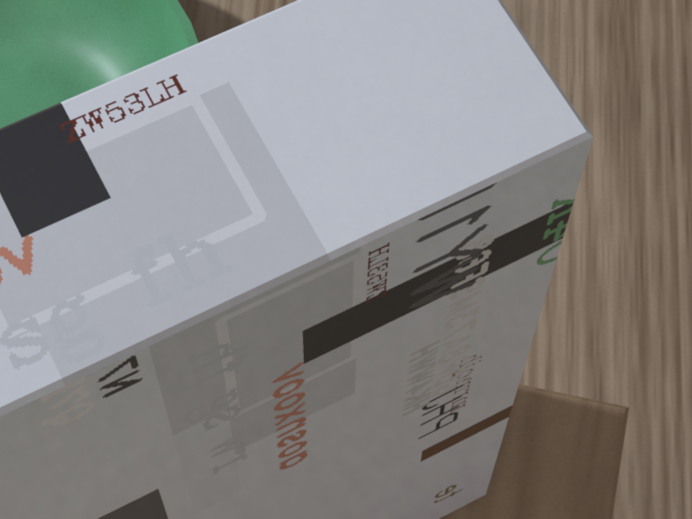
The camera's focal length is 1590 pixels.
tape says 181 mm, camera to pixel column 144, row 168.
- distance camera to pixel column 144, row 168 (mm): 181
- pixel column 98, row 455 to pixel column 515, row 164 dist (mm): 61
